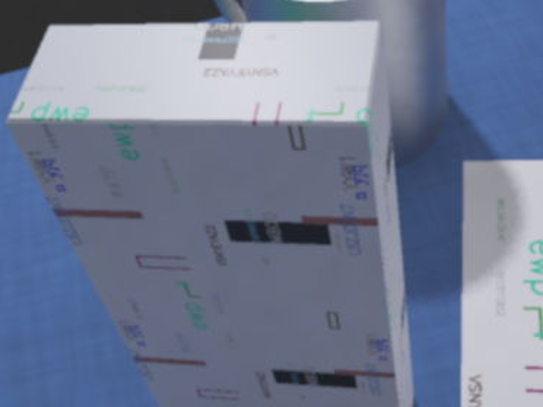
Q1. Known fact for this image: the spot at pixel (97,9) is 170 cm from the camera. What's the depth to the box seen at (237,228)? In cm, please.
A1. 22.4 cm.

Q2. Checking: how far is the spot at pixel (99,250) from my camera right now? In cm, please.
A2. 24.1 cm.

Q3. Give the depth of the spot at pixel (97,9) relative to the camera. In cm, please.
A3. 170 cm.

